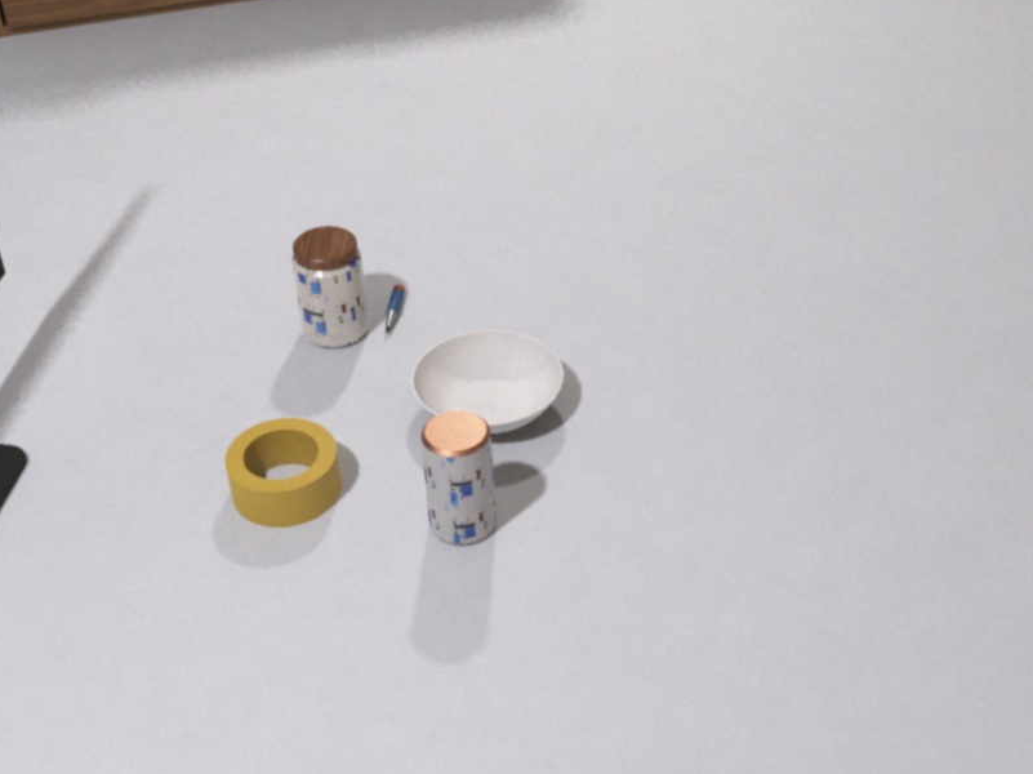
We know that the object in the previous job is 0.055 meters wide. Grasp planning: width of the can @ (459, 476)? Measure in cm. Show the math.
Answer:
Depth ≈ 148.3 cm
Edge pixels: (426, 479), (493, 475)
Apparent span = √((493 − 426)² + (479 − 475)²) = 67 px
Focal length ≈ 1560 px
Real span = depth × apparent span ÷ focal length = 148.3 × 67 ÷ 1560 = 6.4 cm
